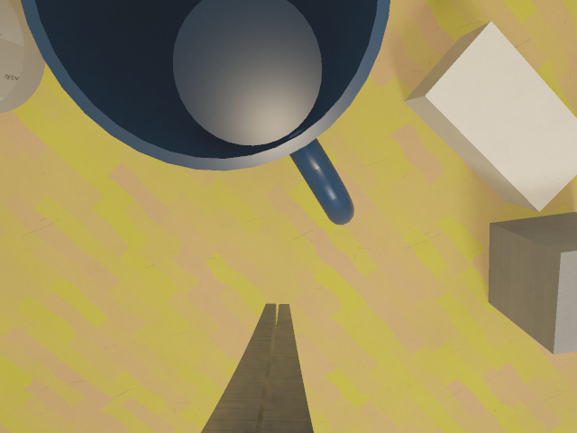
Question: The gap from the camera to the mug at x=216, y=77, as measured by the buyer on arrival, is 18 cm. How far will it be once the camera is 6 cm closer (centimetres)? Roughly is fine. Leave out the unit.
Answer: 12

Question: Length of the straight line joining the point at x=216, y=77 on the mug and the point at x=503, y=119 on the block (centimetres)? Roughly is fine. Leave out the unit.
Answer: 15

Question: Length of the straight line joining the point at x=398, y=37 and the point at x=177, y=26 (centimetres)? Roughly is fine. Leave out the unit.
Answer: 11

